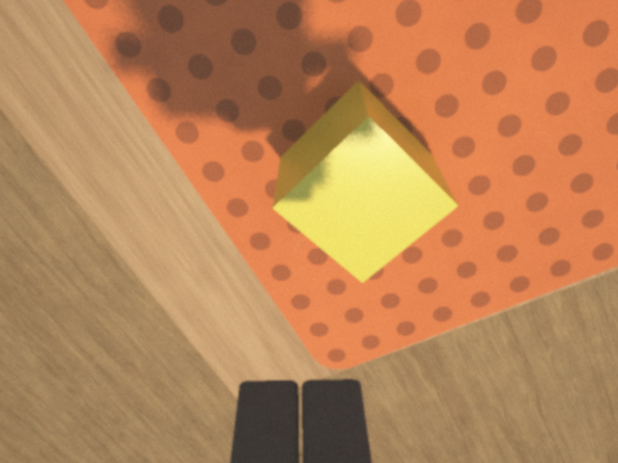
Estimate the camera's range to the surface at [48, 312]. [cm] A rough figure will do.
Somewhere near 107 centimeters.
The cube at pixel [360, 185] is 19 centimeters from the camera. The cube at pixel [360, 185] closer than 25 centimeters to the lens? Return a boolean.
True
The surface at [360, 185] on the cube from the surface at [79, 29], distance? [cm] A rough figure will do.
I get 13 centimeters.
